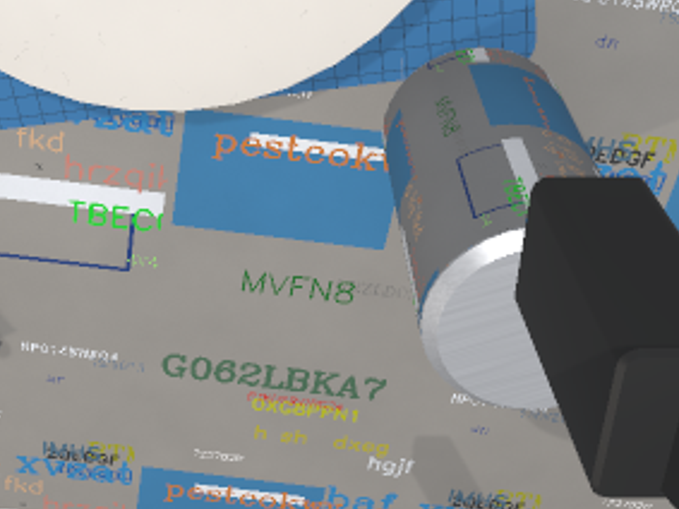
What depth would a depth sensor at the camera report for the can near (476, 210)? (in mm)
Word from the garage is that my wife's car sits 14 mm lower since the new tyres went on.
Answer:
roughly 329 millimetres
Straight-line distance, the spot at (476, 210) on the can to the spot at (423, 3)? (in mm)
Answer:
roughly 105 millimetres
